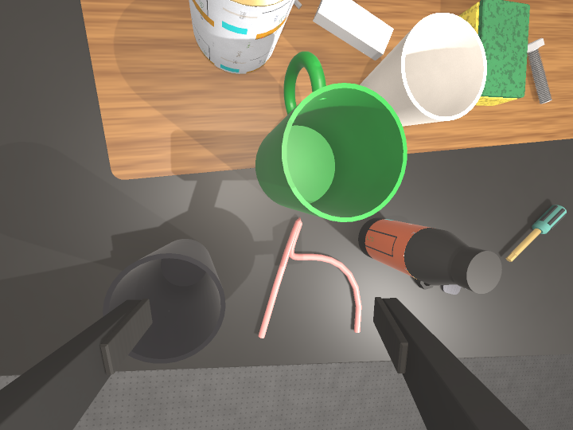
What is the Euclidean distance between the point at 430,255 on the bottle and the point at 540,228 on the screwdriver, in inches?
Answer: 10.3
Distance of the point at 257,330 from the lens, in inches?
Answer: 11.6
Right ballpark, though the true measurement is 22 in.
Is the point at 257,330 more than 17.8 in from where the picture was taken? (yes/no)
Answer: Yes
